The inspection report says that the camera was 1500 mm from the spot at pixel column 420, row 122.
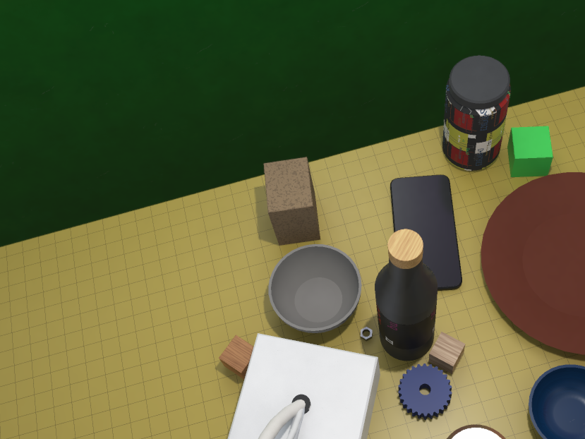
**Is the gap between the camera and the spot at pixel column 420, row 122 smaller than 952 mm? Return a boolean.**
false

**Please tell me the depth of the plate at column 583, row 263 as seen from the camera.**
902 mm

